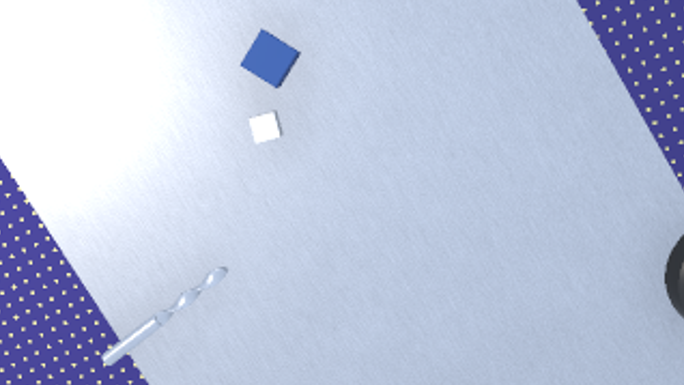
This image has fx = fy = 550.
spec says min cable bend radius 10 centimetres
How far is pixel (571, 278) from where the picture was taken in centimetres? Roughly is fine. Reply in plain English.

Around 44 centimetres.

